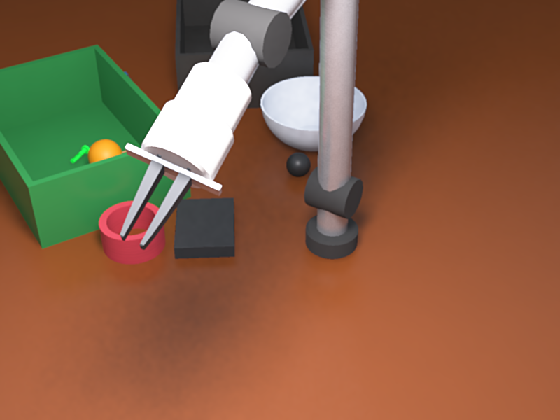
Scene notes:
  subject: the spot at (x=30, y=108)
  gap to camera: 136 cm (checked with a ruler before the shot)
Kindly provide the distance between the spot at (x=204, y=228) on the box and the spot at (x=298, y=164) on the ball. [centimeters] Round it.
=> 19 cm
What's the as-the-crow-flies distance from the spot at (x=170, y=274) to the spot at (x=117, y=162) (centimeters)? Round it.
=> It comes to 17 cm.
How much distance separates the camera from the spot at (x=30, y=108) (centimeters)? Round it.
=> That's given as 136 cm.
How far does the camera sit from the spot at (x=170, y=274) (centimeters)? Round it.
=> 109 cm.
